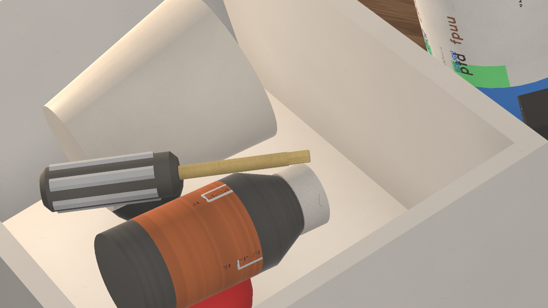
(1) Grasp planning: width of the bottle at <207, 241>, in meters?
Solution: 0.045 meters
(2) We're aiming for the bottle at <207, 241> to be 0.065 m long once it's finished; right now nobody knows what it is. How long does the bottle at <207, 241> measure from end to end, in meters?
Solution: 0.105 meters
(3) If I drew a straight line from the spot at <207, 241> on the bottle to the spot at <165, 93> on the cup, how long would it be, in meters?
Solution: 0.1 meters
